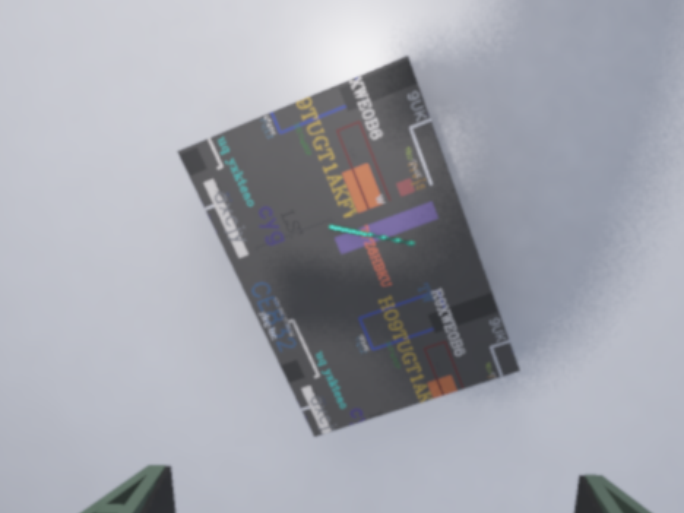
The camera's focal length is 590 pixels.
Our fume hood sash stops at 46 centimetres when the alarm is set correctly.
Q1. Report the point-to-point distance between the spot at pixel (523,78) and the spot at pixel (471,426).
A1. 25.8 centimetres

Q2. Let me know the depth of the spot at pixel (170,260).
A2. 43.7 centimetres

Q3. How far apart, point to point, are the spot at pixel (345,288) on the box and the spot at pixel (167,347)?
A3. 18.2 centimetres

